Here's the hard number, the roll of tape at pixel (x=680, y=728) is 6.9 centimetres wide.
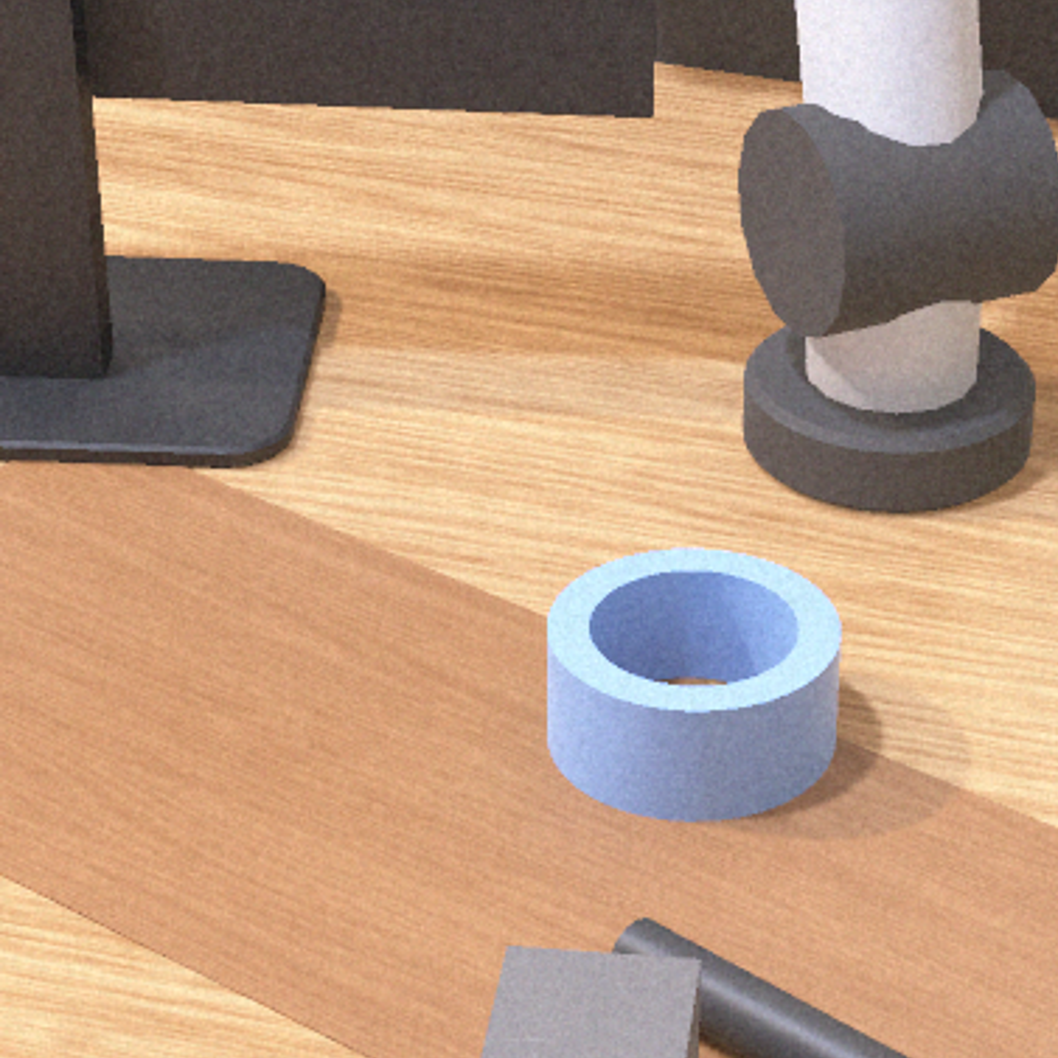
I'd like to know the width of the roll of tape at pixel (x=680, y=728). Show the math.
Real size ~ 6.9 cm (given)
Answer: 6.9 cm
